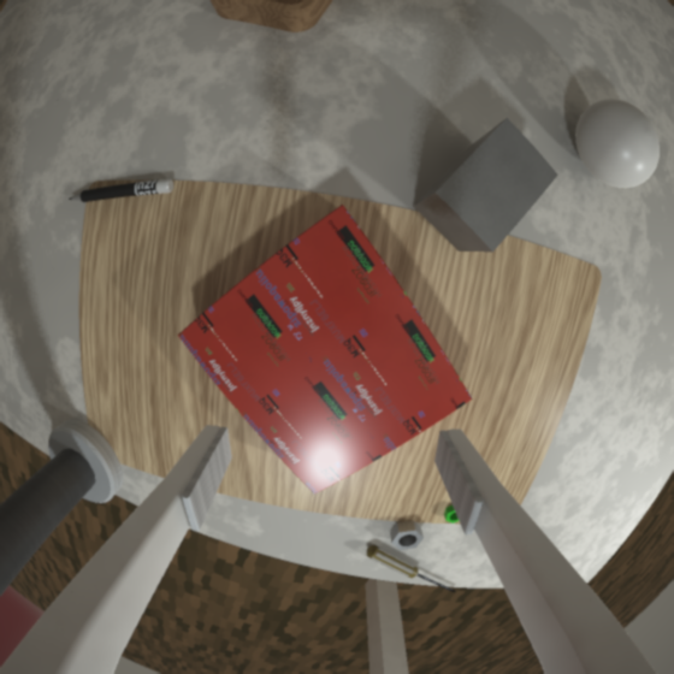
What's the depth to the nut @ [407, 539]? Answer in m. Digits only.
0.277
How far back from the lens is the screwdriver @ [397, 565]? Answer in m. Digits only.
0.277
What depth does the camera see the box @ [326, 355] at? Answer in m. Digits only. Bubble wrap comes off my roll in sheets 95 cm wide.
0.204
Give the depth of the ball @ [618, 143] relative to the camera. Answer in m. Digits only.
0.144
